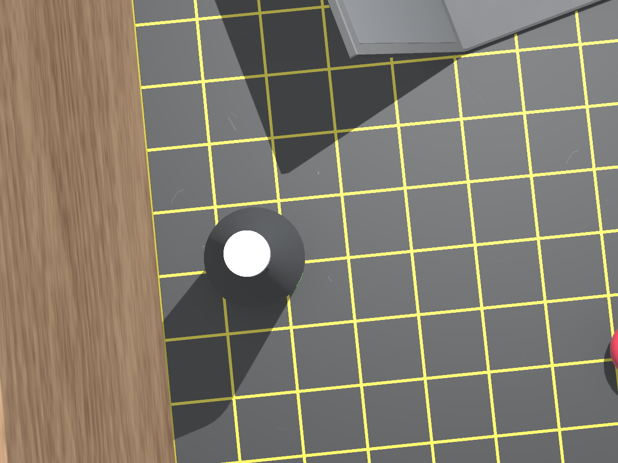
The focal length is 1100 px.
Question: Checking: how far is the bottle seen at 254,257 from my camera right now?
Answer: About 71 centimeters

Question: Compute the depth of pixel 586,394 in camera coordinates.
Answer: About 100.7 centimeters

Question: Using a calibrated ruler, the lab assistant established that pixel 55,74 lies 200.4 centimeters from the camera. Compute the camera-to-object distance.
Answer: 200.4 centimeters

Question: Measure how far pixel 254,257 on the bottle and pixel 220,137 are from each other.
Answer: About 35.1 centimeters

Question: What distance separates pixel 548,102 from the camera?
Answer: About 109.4 centimeters

